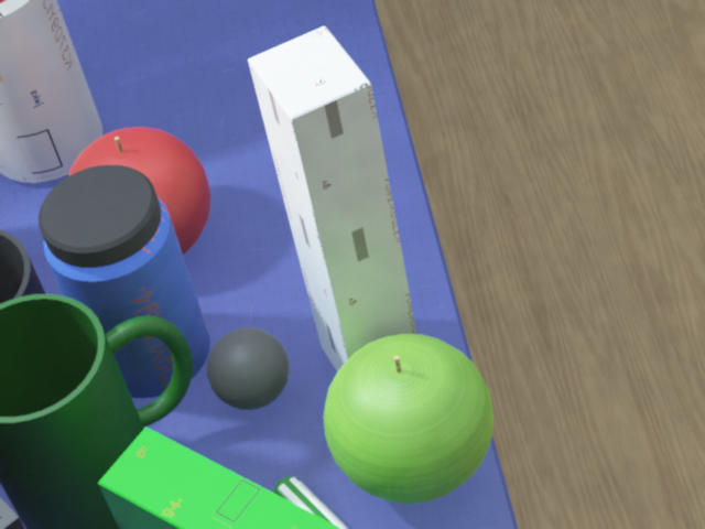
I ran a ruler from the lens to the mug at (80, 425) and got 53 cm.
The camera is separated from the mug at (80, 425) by 53 cm.
